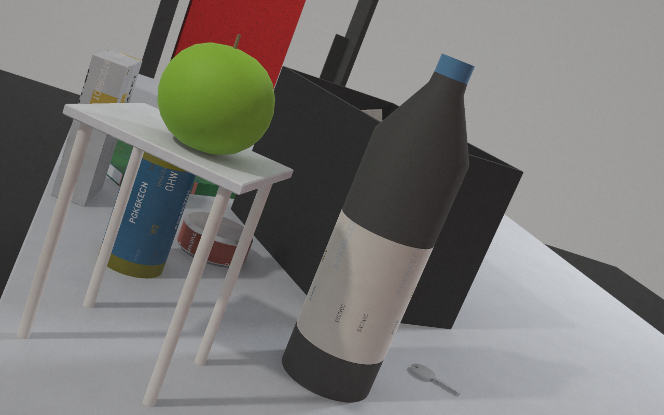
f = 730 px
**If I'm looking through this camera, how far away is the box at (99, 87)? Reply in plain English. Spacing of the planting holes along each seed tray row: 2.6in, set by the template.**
Along the camera's viewing axis, the box at (99, 87) is 32.3in out.

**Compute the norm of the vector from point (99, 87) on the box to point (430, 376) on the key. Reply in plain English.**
Between point (99, 87) on the box and point (430, 376) on the key, the distance is 19in.

